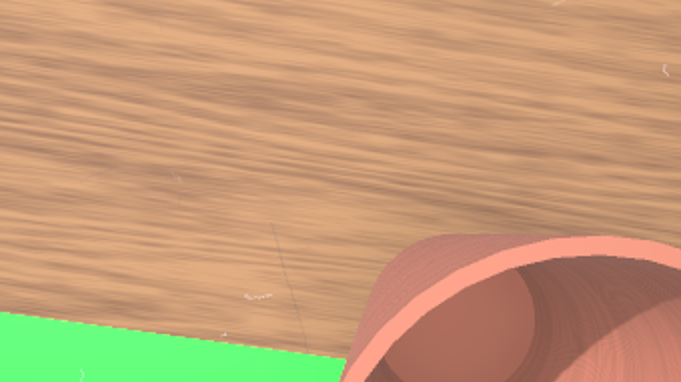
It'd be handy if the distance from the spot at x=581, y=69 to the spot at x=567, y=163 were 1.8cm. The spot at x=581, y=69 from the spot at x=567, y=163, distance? Just about 3.2cm.
